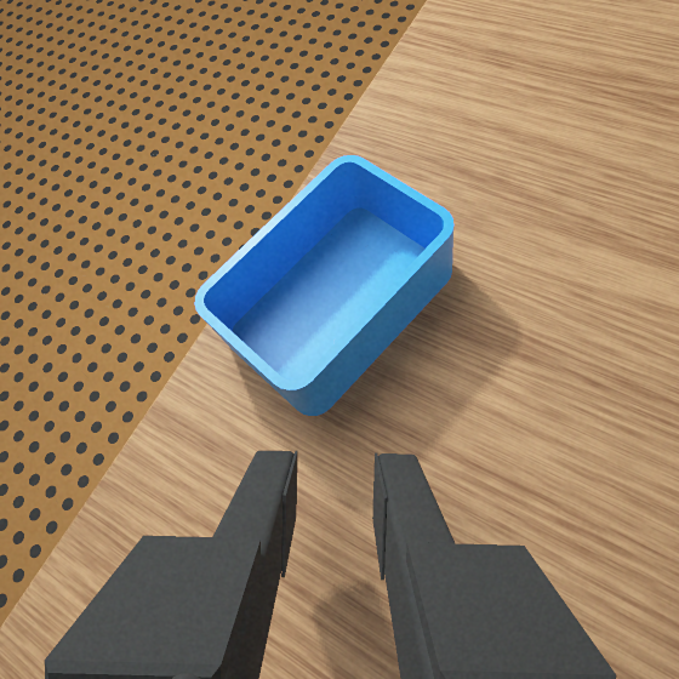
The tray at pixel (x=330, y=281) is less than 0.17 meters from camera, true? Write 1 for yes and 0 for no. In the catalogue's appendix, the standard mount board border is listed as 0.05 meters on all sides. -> 0
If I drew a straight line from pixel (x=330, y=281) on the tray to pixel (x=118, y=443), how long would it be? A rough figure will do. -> 0.8 meters
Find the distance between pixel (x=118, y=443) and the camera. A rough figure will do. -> 0.91 meters
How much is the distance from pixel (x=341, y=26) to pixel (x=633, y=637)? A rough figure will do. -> 1.35 meters
